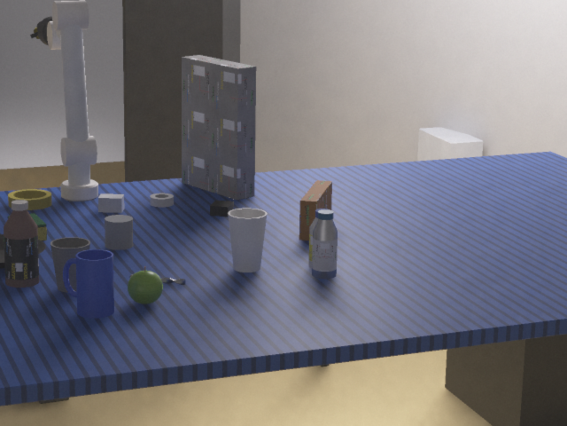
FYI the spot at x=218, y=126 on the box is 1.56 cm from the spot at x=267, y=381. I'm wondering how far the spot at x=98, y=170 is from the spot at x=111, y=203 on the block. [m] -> around 4.34 m
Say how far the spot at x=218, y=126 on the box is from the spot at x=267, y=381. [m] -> About 1.56 m, going by the photo. Is 1.56 cm a typo?
